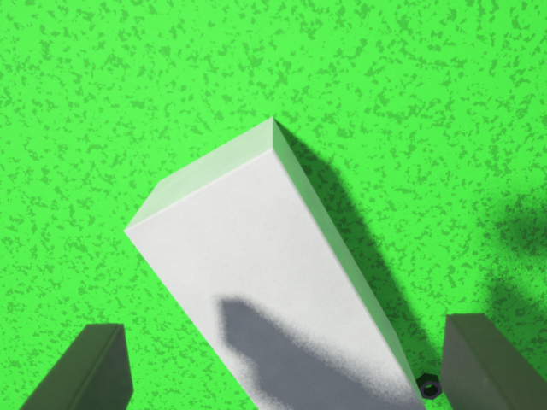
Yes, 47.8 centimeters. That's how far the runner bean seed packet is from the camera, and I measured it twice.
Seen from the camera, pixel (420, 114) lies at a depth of 21.5 centimeters.
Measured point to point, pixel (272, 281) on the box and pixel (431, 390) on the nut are 15.3 centimeters apart.
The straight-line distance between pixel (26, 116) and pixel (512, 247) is 24.8 centimeters.
